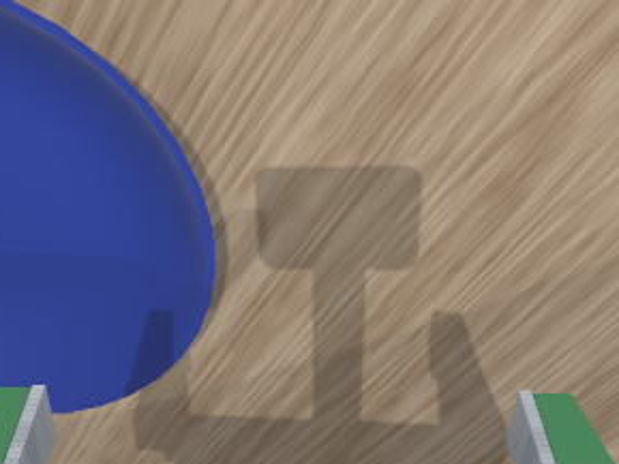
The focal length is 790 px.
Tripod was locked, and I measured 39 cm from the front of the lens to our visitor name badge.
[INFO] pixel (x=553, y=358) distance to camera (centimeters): 29
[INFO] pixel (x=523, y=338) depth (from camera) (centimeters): 28
